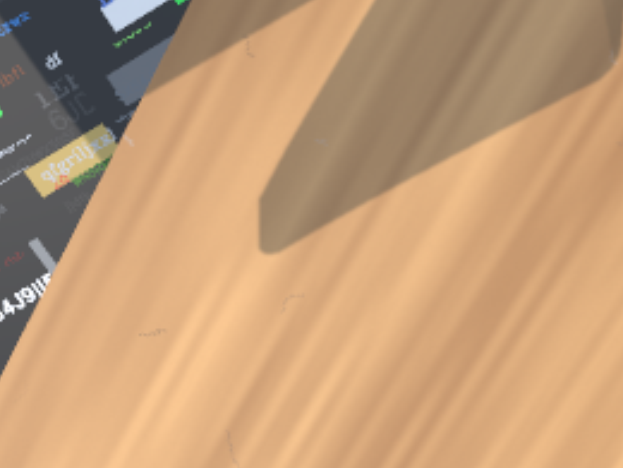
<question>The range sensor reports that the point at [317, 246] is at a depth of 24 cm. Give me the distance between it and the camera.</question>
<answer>24 cm.</answer>
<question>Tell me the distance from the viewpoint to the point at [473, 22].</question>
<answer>22.5 cm.</answer>
